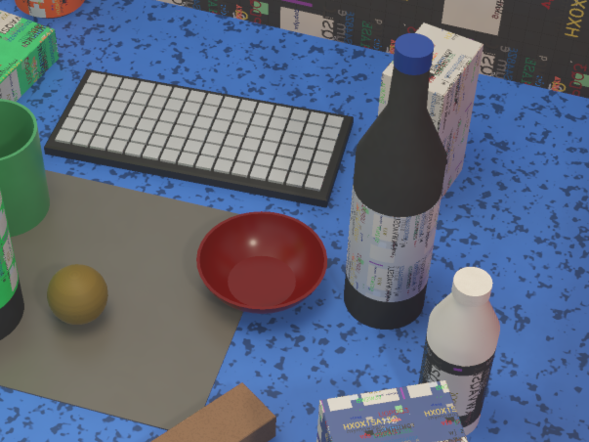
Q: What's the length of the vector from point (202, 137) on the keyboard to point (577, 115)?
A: 40.9 centimeters
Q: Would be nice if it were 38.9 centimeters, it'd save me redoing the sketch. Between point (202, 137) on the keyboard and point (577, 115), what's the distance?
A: 40.9 centimeters
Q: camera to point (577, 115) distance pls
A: 136.9 centimeters
